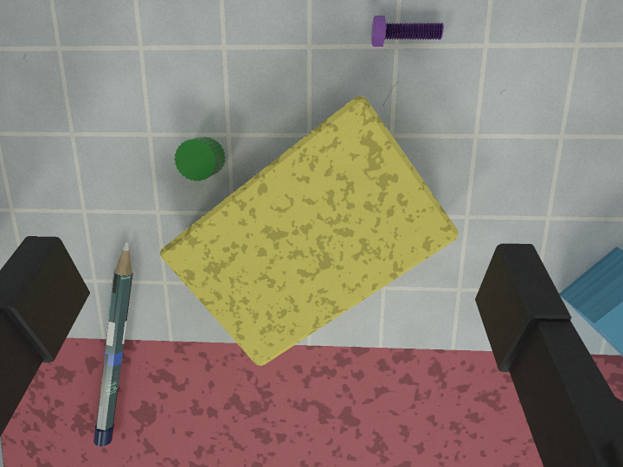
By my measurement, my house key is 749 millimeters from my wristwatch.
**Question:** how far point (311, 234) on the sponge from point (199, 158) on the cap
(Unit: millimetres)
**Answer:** 54

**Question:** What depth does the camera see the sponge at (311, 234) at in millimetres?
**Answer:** 158

